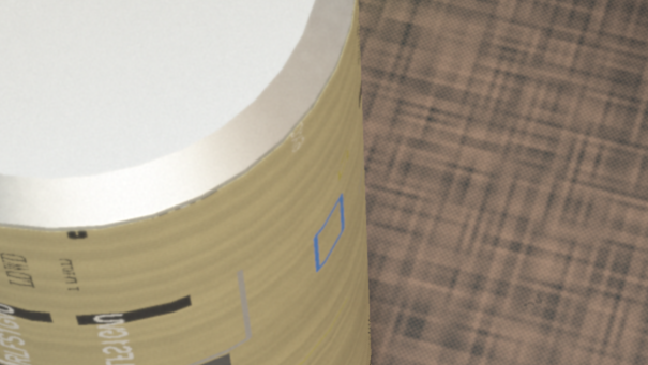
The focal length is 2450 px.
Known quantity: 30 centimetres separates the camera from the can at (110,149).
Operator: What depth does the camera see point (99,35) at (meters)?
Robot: around 0.308 m
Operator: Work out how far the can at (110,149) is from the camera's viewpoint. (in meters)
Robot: 0.3 m
